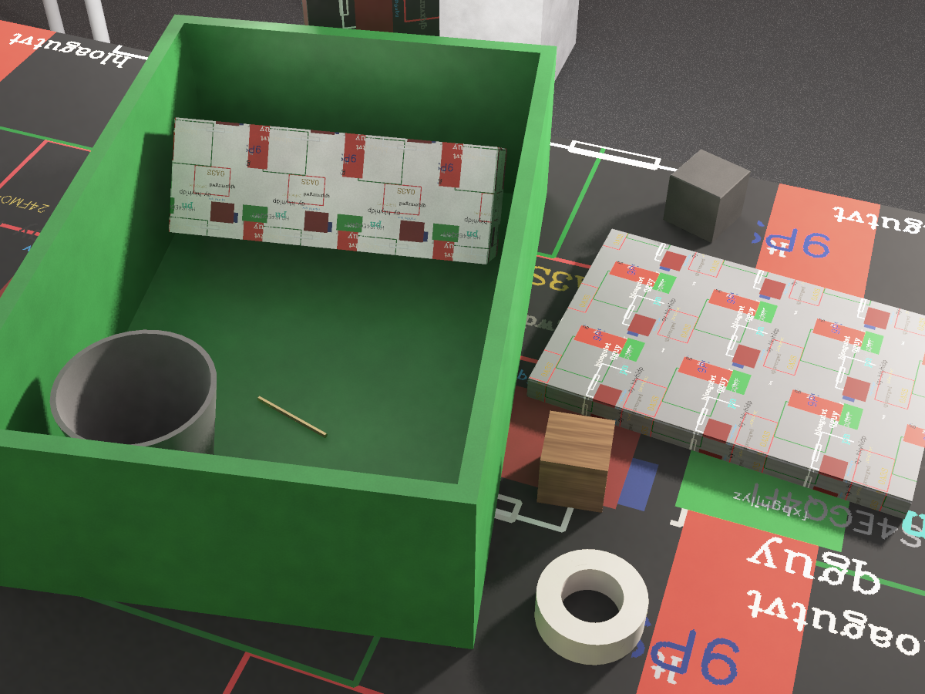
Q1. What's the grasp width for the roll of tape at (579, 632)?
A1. 5.7 centimeters

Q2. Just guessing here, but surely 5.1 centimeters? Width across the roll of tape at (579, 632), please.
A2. 5.7 centimeters

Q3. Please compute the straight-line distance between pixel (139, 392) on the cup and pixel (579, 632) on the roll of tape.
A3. 27.8 centimeters

